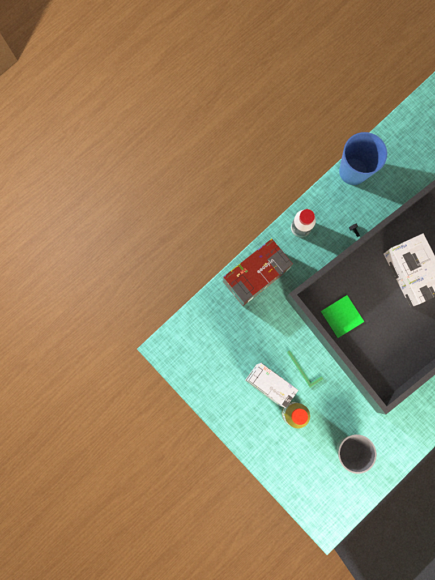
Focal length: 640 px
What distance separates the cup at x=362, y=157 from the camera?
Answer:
1368 mm
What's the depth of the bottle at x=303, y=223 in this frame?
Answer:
1275 mm
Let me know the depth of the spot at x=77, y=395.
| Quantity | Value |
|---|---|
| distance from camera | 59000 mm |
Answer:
I think there's been a mix-up: it looks like 2171 mm, not 59000 mm.
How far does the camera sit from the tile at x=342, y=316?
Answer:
1333 mm
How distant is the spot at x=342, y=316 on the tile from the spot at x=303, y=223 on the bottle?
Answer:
217 mm
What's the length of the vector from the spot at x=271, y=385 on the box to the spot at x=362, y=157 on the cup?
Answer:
543 mm
